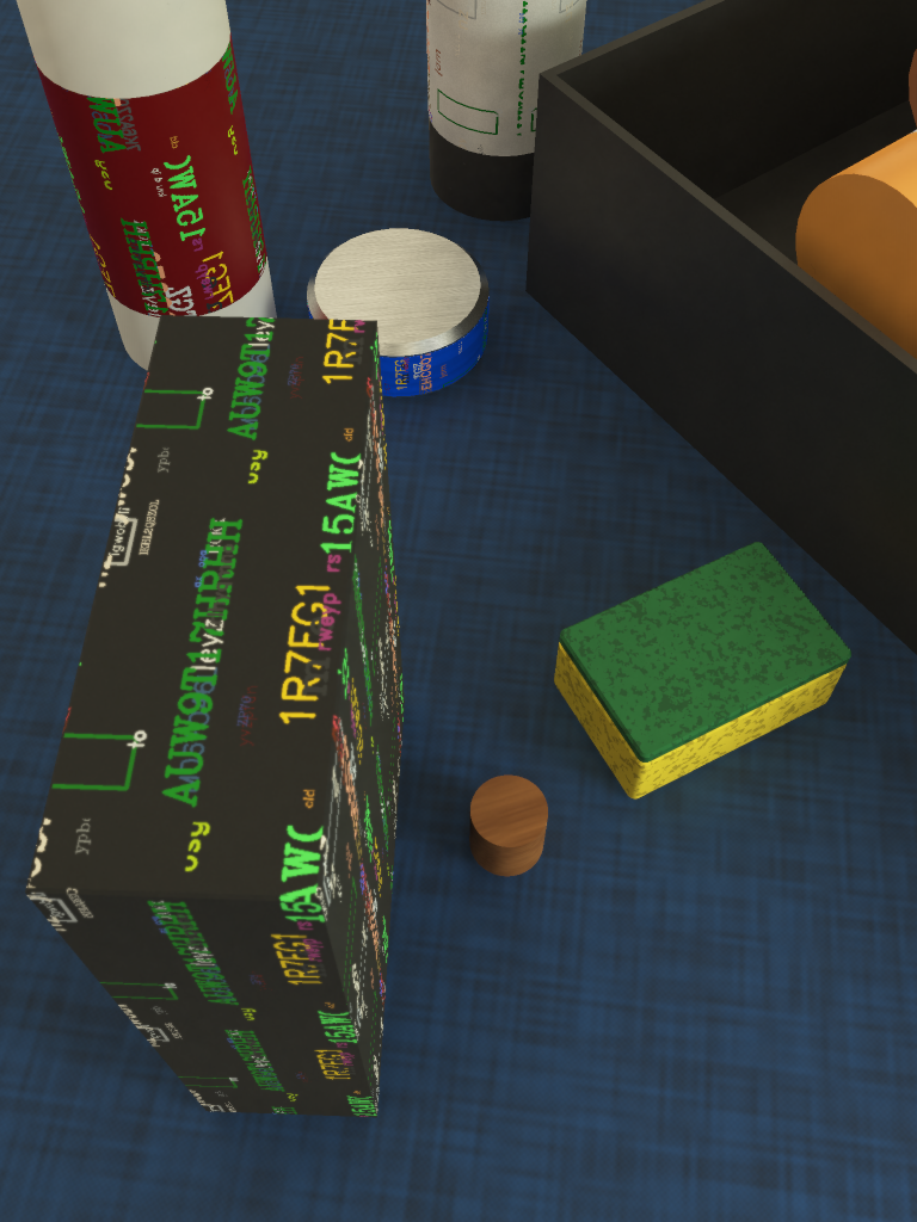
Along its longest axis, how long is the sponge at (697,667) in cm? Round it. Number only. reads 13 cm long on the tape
13
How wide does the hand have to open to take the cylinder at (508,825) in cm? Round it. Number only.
3
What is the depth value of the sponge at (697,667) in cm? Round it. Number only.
60
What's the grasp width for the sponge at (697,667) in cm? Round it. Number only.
9
